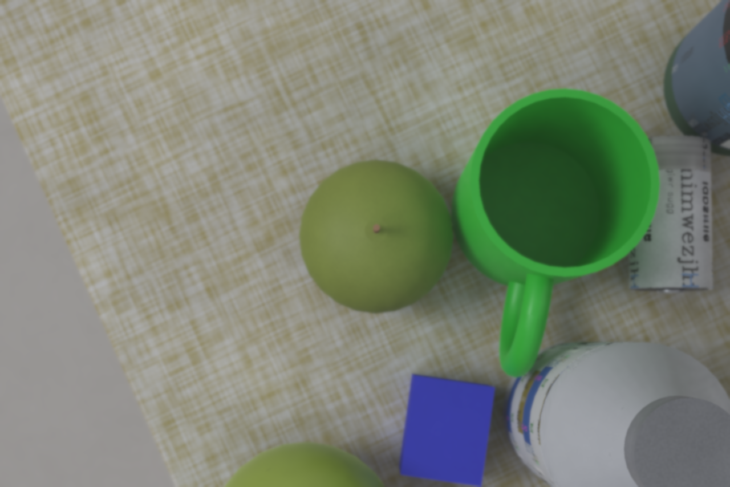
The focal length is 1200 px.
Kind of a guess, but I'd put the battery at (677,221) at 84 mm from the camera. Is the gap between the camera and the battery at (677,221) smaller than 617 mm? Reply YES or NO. YES
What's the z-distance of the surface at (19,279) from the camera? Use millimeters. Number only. 1133
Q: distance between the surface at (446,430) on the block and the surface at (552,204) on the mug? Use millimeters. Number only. 107
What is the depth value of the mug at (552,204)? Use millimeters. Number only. 505
